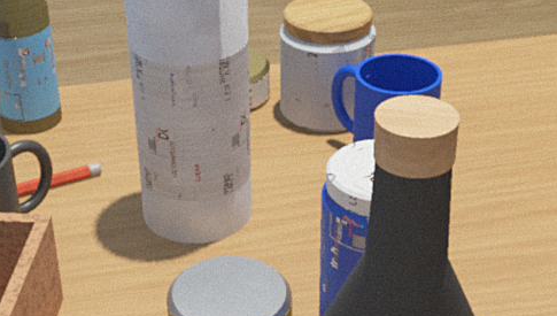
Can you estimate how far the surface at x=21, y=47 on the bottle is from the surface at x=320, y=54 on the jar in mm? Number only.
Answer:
260
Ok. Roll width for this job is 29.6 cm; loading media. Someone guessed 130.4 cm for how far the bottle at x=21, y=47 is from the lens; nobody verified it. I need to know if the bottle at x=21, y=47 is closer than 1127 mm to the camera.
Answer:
Yes.
